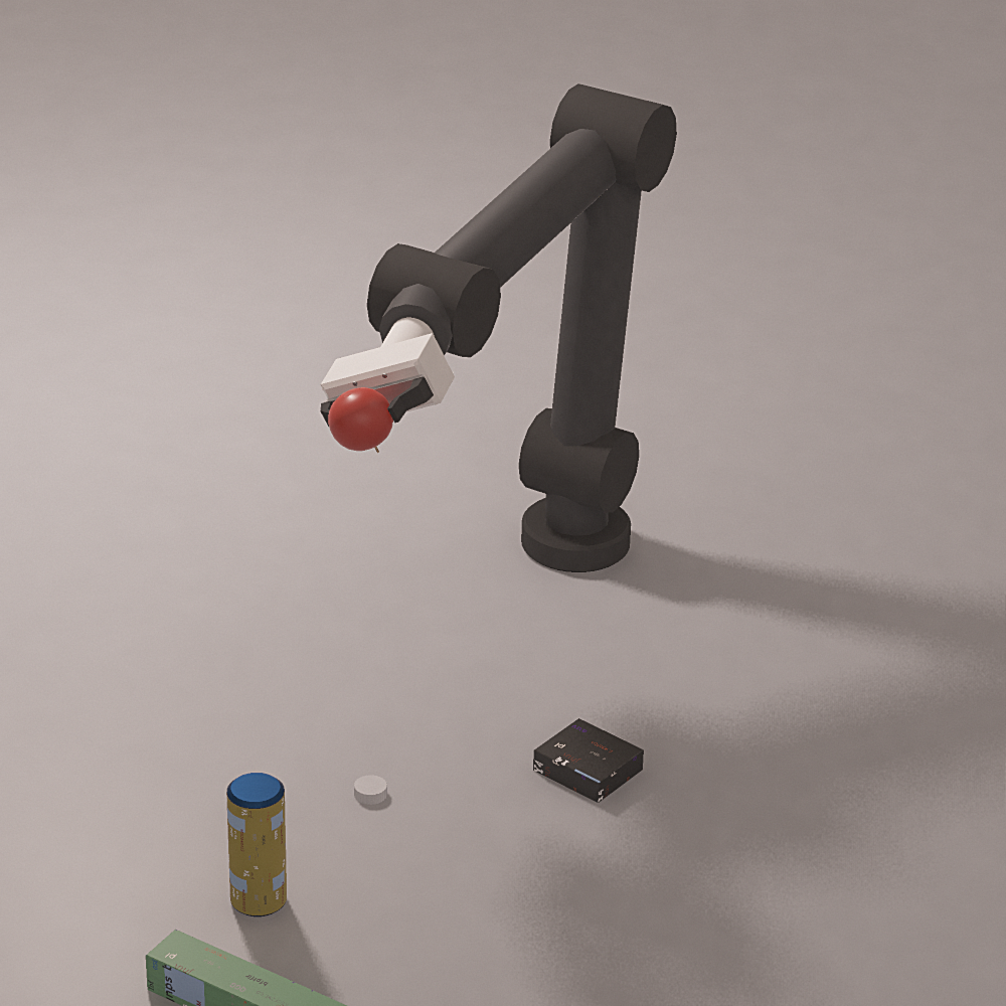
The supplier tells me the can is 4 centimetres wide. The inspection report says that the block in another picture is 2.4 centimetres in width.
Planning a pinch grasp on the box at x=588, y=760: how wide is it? In reality, the box at x=588, y=760 is 7 centimetres wide.
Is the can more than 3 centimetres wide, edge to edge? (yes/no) yes
